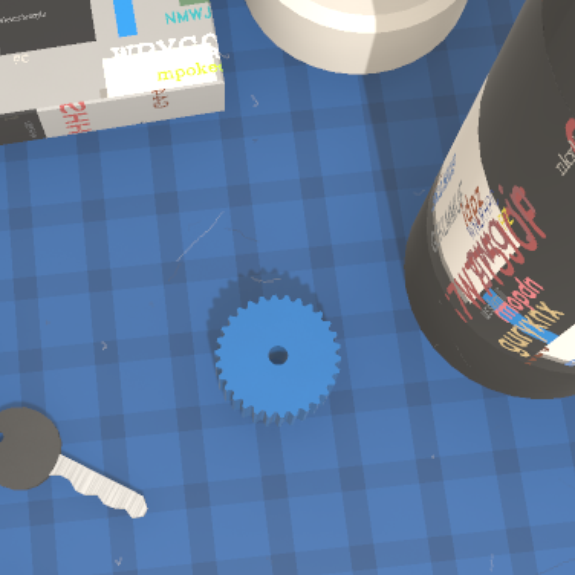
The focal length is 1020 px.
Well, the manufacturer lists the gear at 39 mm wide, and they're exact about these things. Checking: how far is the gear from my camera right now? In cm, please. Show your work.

True size = 3.9 cm (from the question)
Opposite edges: (216, 360), (340, 360)
Size in pixels = 340 − 216 = 124 px
Depth = focal length × true size / size in pixels = 1020 × 3.9 / 124 = 32.1 cm
